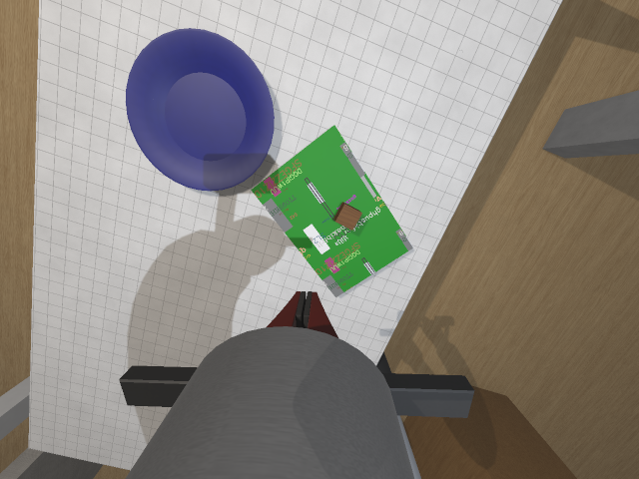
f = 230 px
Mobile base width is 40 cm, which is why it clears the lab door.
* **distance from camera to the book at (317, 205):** 36.7 cm.
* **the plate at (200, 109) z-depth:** 34.3 cm.
